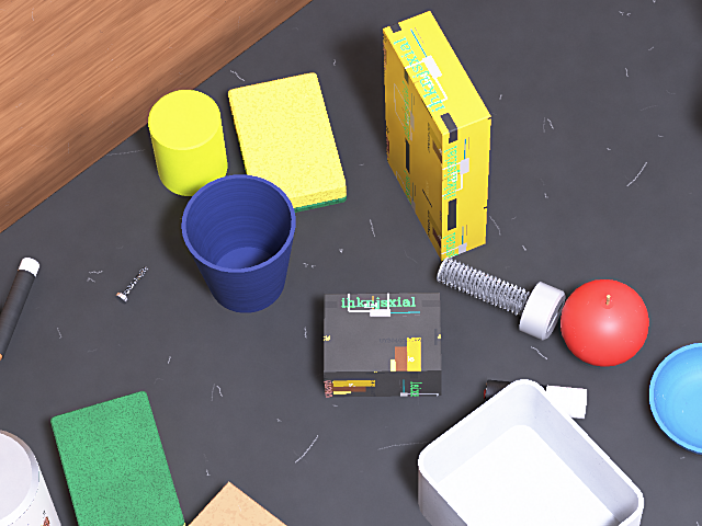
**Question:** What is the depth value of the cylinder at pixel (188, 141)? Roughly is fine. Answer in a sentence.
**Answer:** Along the camera's viewing axis, the cylinder at pixel (188, 141) is 1.6 m out.

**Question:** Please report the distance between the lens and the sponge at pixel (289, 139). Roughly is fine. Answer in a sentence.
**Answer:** The scene depth at the sponge at pixel (289, 139) is 1.6 m.

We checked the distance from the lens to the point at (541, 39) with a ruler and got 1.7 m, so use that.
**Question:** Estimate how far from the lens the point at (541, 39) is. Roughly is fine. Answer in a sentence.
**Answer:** The point at (541, 39) has a depth from the camera of 1.7 m.

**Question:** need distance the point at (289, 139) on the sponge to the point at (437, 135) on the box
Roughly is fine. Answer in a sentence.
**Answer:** Going straight from the point at (289, 139) on the sponge to the point at (437, 135) on the box covers 0.2 m.

